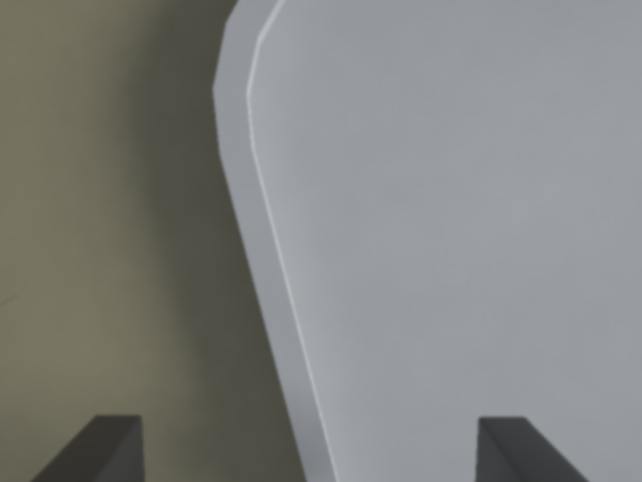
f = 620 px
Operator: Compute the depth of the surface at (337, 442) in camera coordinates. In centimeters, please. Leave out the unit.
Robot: 15.3
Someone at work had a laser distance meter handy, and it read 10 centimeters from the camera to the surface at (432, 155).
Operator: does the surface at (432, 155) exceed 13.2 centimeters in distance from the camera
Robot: no
